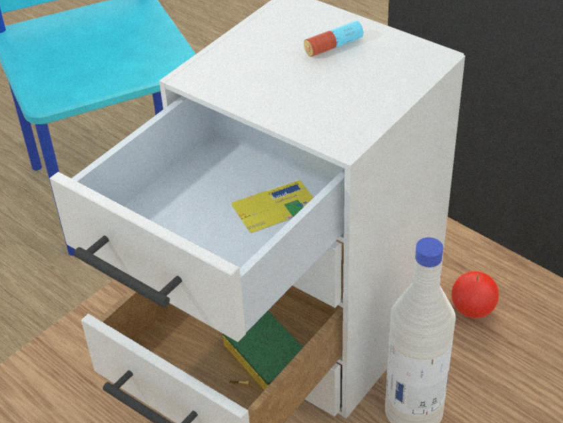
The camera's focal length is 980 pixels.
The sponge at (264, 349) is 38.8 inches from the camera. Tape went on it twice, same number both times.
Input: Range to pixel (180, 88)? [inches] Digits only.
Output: 35.6
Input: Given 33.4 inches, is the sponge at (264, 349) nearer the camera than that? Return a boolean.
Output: False
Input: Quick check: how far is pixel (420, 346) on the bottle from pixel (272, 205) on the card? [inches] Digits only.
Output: 7.8
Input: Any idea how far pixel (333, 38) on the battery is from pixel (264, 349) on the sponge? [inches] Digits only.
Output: 12.3
